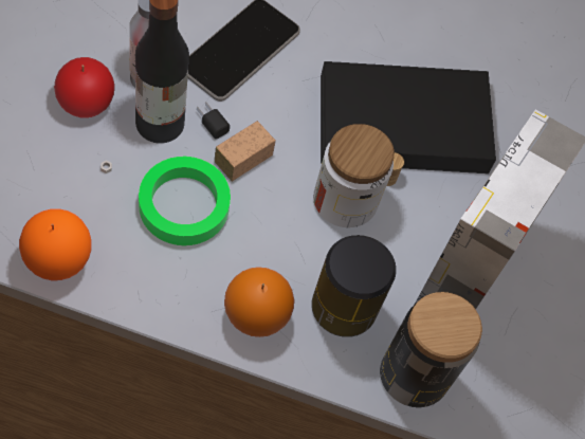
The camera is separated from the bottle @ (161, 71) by 1204 mm.
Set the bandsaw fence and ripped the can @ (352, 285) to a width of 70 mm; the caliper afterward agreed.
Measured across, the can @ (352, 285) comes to 70 mm.
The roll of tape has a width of 105 mm.
